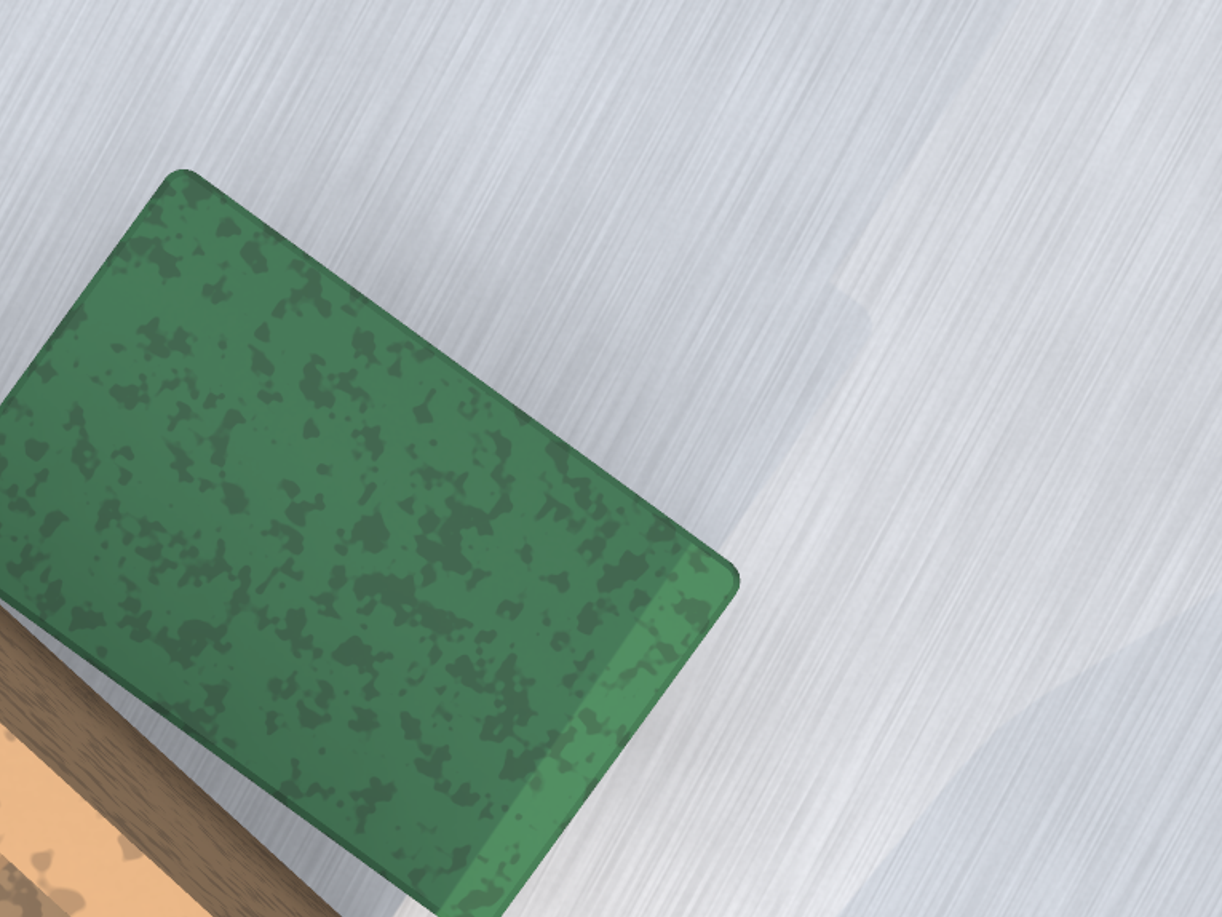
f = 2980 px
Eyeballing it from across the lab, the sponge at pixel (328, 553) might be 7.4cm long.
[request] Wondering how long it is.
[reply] 8.5cm
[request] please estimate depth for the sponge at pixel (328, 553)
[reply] 35.9cm
